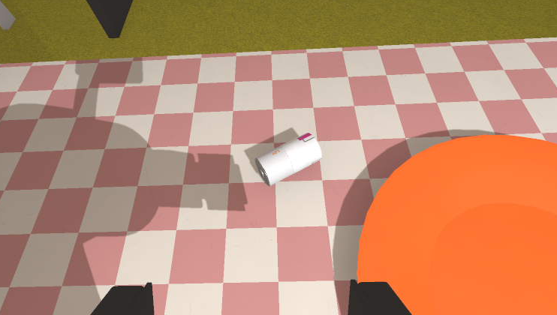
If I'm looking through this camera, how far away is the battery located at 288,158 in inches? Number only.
8.9

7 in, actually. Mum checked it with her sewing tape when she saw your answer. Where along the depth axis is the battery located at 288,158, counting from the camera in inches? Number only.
7

